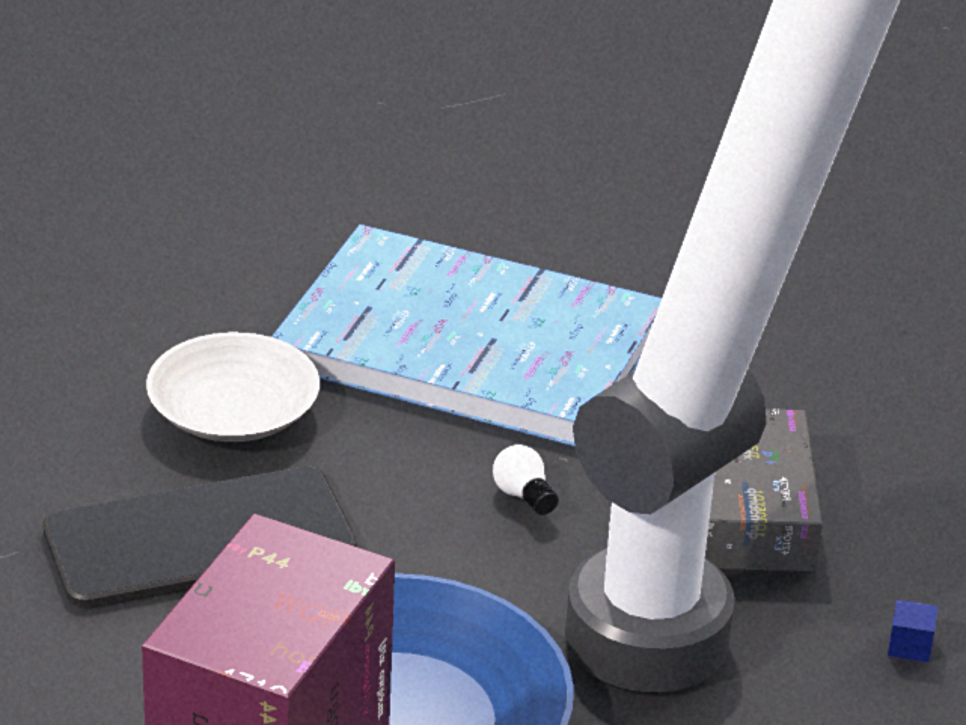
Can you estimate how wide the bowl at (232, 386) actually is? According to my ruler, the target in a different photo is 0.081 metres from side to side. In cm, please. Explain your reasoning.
Depth ≈ 156.8 cm
Opposite edges: (146, 387), (318, 387)
Span in pixels = 318 − 146 = 172 px
Focal length ≈ 3000 px
True span = depth × span in pixels ÷ focal length = 156.8 × 172 ÷ 3000 = 9.0 cm
